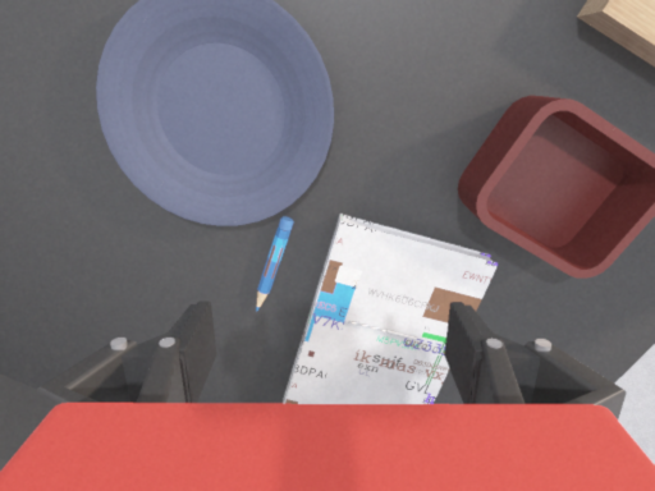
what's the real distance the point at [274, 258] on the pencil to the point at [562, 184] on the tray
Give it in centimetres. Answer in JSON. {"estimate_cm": 24.4}
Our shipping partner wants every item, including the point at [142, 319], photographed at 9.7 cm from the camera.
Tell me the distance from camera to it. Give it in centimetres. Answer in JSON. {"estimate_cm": 40.6}
